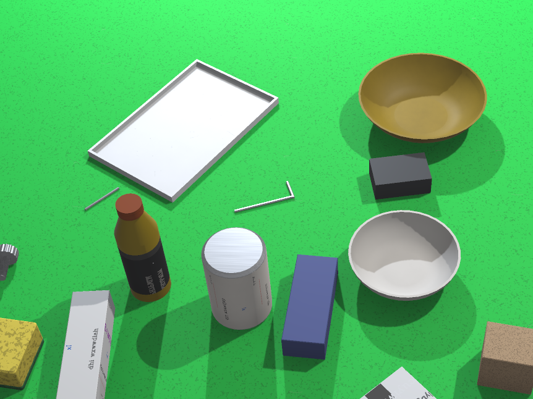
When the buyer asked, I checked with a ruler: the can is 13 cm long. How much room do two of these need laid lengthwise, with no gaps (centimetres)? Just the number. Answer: 26
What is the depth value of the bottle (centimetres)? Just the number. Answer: 114.6
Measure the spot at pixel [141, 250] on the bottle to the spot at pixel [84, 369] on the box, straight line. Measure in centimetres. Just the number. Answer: 15.3
